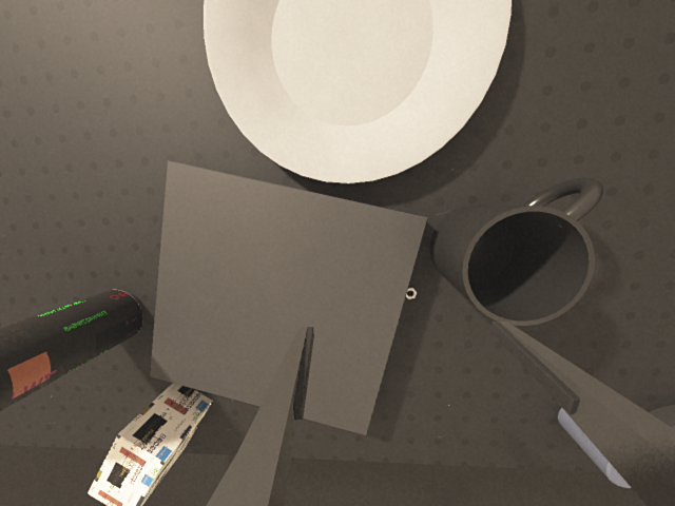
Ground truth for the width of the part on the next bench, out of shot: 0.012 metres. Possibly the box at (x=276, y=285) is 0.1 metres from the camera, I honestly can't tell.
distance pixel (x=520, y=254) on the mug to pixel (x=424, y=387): 0.152 metres
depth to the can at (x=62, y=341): 0.202 metres
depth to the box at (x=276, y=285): 0.228 metres
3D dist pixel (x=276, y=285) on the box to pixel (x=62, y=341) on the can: 0.164 metres
